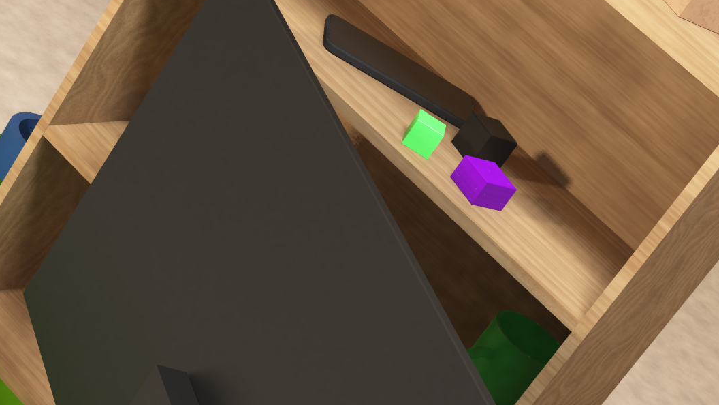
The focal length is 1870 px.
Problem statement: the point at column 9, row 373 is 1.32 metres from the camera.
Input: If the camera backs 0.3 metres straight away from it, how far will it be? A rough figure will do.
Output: 1.62 metres.
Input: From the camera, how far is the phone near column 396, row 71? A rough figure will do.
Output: 1.24 metres.
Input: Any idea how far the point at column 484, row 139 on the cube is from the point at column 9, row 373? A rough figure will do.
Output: 0.39 metres.
